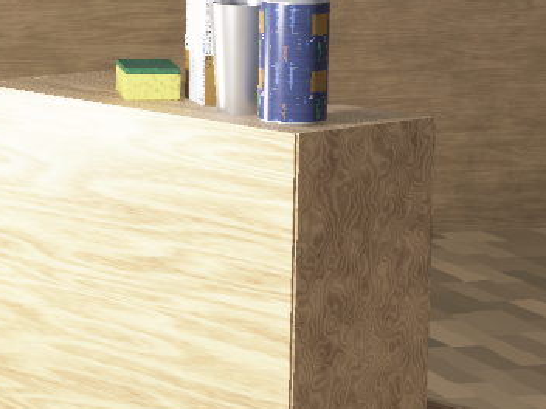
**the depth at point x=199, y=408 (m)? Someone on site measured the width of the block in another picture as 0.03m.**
2.61

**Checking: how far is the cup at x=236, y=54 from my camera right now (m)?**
2.58

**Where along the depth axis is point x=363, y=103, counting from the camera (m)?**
5.33

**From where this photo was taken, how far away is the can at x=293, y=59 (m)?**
2.51

